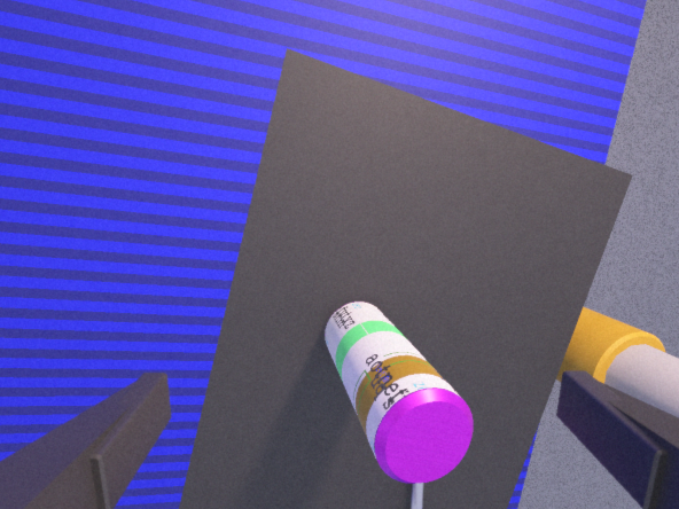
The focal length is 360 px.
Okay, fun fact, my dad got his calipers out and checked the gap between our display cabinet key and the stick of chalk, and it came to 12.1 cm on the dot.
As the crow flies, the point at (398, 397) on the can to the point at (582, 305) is 27.5 cm.
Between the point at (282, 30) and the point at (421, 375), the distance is 23.8 cm.
